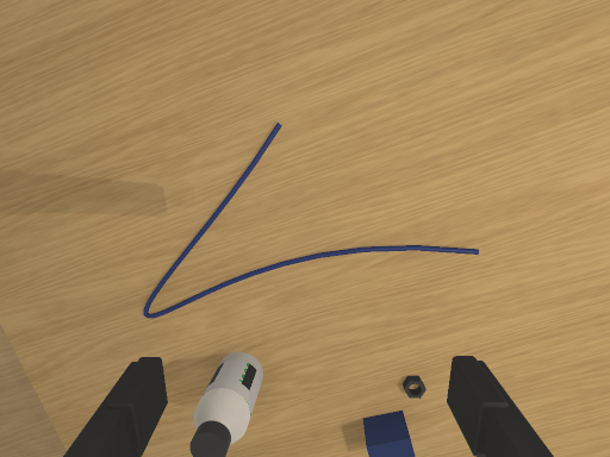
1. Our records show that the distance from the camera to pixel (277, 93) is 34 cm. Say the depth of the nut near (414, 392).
About 38.2 cm
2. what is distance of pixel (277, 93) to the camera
34 cm
